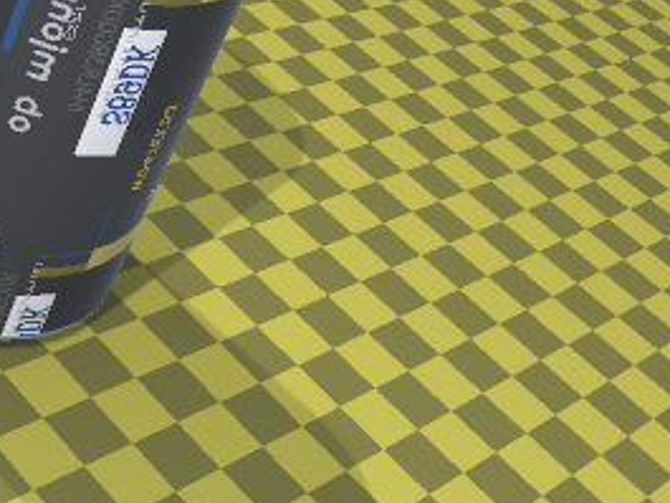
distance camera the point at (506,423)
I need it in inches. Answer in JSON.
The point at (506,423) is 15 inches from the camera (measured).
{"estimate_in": 15}
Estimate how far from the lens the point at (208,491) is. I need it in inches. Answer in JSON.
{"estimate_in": 12.4}
